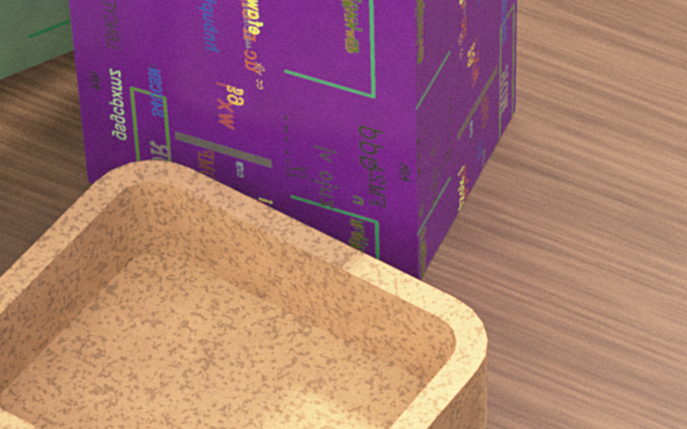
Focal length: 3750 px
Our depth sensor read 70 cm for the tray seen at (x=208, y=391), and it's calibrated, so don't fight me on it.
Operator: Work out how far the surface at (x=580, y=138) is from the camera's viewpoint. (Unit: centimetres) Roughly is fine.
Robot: approximately 75 cm
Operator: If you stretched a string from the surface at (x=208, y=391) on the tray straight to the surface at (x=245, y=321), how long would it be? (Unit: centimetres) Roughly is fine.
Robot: approximately 2 cm
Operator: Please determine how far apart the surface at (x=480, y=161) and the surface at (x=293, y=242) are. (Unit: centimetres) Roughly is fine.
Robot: approximately 6 cm
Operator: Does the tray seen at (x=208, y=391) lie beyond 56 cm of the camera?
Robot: yes
